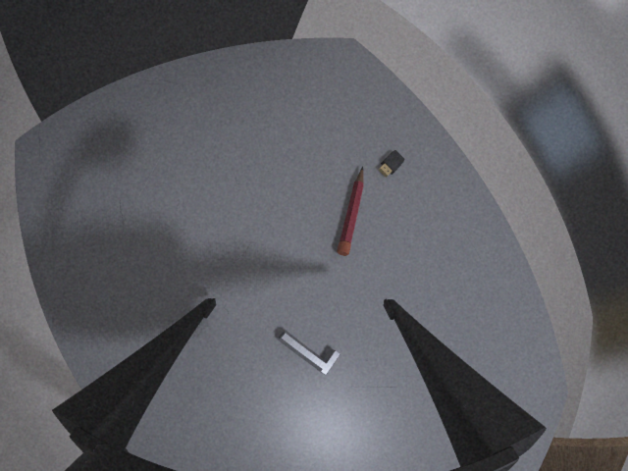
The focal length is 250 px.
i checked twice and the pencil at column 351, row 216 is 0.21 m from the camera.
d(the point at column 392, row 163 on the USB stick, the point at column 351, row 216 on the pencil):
0.094 m.
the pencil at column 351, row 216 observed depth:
0.21 m.
